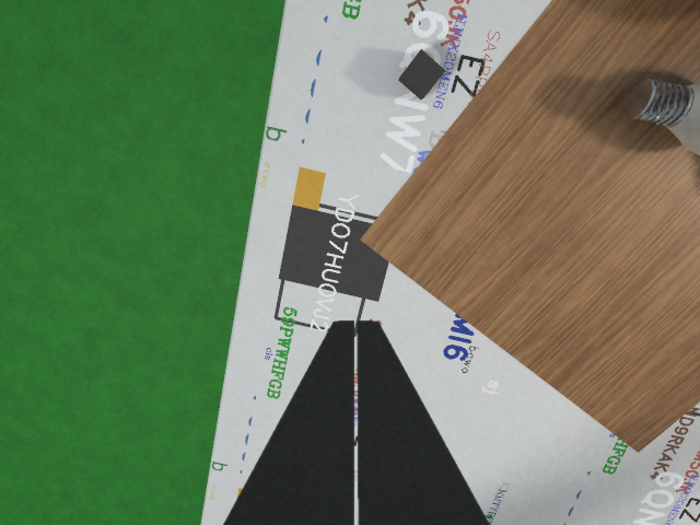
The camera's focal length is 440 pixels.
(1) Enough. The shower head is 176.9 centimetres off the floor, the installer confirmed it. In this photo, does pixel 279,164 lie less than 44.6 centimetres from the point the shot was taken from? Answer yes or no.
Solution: Yes.
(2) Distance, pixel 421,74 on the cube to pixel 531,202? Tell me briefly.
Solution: The distance is about 12.7 centimetres.
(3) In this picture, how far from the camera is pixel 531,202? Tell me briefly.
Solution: Roughly 33.2 centimetres.
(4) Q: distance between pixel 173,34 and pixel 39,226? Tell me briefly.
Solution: Straight line: 65.2 centimetres.
